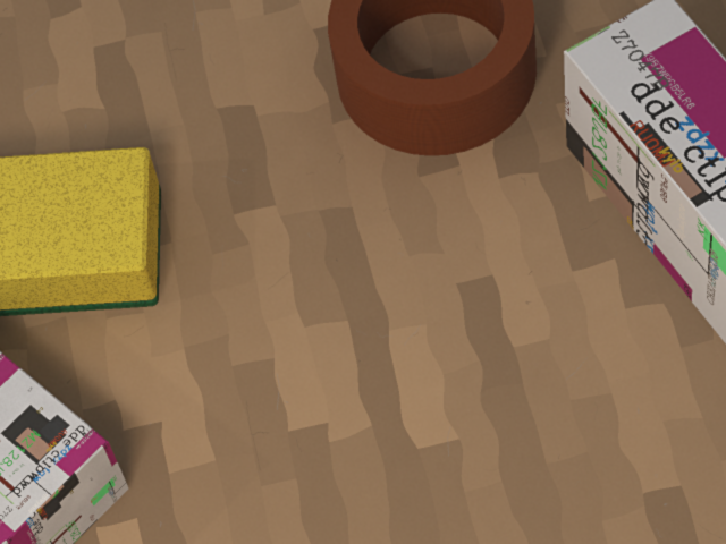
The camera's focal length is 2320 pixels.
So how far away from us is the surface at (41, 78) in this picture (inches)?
49.5 inches
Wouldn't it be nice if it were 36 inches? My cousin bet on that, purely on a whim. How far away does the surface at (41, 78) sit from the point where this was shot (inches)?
49.5 inches
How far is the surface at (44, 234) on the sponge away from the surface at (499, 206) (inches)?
9.1 inches
